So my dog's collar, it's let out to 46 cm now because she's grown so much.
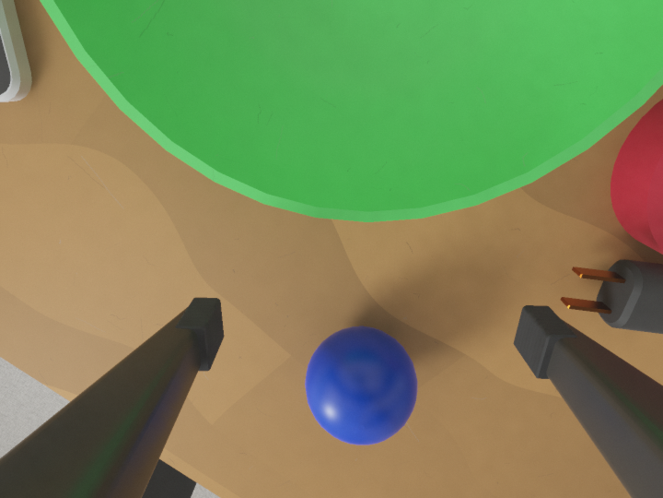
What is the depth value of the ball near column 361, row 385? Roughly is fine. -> around 13 cm
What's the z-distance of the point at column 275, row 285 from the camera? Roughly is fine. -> around 16 cm
